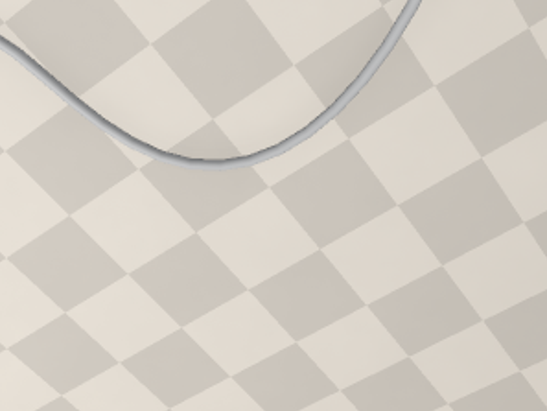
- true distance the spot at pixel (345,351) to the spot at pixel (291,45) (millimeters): 219
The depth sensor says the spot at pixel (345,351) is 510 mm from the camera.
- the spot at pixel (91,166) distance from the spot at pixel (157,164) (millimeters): 39
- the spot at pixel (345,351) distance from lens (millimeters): 510
